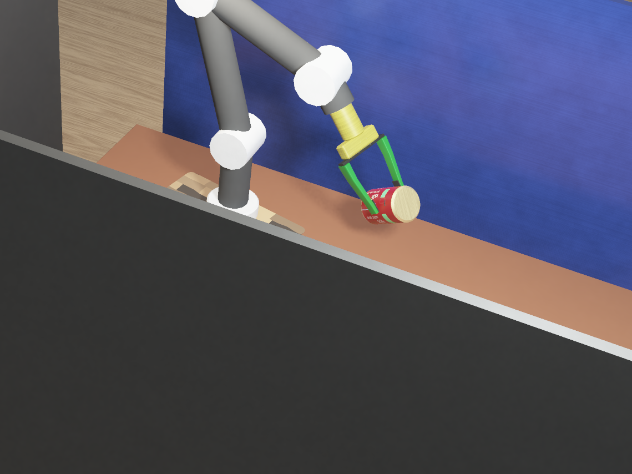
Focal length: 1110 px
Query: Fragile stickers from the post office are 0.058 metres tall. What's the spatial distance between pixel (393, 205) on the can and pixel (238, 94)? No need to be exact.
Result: 0.4 metres
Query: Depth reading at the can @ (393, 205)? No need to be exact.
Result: 2.2 metres
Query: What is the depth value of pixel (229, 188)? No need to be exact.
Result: 2.4 metres
